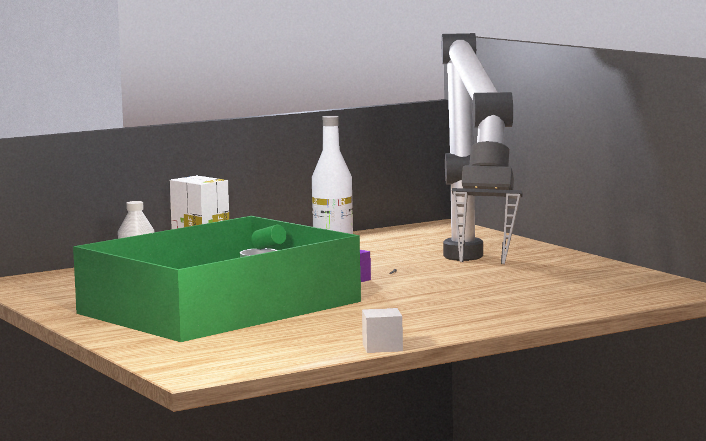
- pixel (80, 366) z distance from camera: 3.6 m
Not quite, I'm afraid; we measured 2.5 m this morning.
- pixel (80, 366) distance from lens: 2.5 m
